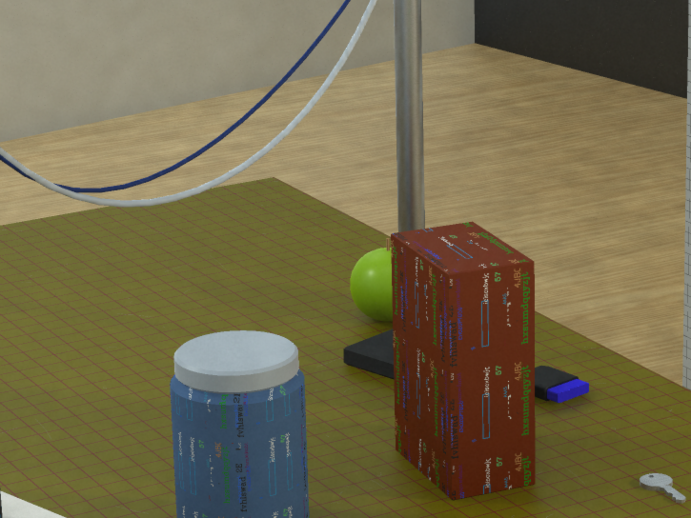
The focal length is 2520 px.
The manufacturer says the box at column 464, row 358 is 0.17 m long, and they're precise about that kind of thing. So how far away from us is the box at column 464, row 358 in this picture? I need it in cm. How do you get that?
Real span = 17.0 cm (from the question)
Edges: (461, 223), (468, 496)
Span in the image = sqrt((468 - 461)**2 + (496 - 223)**2) = 273 px
Distance from the camera = focal length * real span / span in the image = 2520 * 17.0 / 273 = 156.9 cm
